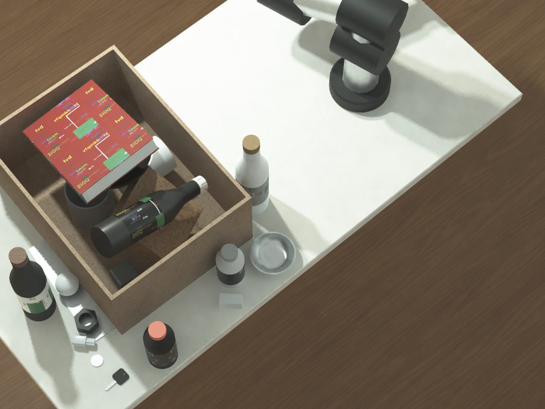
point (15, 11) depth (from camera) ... 3.58 m.
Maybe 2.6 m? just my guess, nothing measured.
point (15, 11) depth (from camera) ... 3.58 m.
